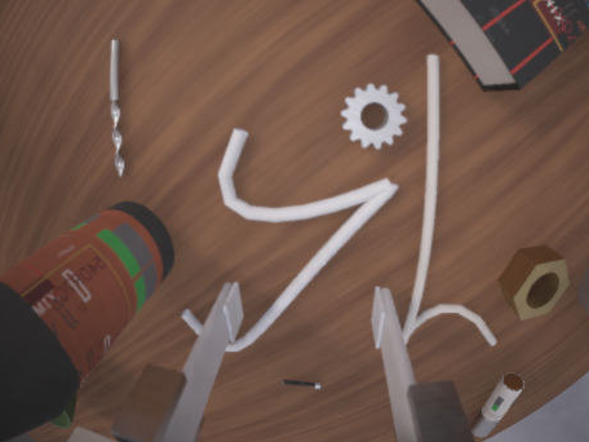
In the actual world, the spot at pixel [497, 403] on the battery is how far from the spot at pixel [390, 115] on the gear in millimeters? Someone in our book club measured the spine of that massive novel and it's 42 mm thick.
Straight line: 232 millimetres.
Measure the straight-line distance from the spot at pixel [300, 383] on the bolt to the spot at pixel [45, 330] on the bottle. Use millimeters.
They're about 160 millimetres apart.
